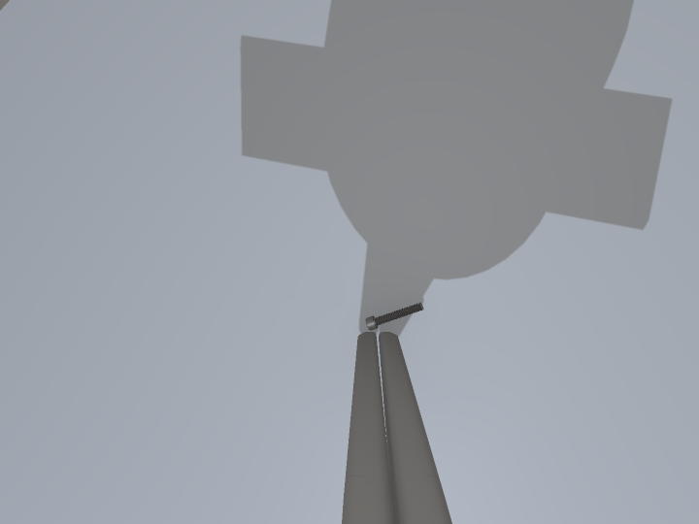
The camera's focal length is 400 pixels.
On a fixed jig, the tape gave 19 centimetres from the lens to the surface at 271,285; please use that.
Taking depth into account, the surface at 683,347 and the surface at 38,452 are 33.3 centimetres apart.
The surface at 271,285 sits 19 centimetres from the camera.
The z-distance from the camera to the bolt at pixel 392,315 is 17.6 centimetres.
